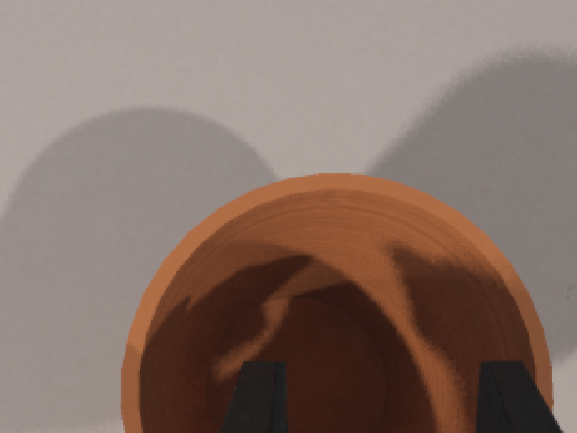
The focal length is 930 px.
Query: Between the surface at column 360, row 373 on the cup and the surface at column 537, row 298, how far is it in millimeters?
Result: 56 mm
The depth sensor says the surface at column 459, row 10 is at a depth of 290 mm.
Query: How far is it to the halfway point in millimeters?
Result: 145 mm
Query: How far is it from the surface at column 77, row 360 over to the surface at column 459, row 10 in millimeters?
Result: 156 mm
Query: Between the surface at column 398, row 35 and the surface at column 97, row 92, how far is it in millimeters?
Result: 92 mm
